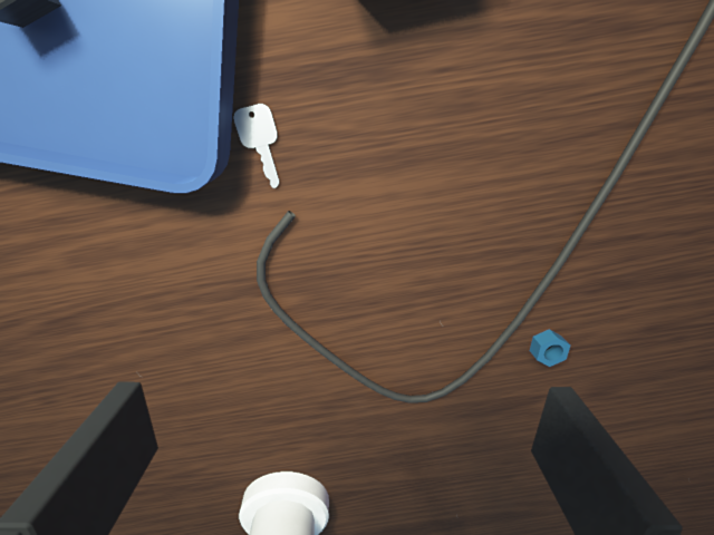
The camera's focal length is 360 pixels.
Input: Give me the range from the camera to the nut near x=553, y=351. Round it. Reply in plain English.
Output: Seen from the camera, the nut near x=553, y=351 lies at a depth of 32 cm.
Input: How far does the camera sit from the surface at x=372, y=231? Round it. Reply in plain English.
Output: The surface at x=372, y=231 sits 27 cm from the camera.
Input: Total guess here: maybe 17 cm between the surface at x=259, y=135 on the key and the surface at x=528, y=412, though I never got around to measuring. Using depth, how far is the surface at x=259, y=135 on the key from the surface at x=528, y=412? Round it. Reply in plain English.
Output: The vector from the surface at x=259, y=135 on the key to the surface at x=528, y=412 has a length of 34 cm.
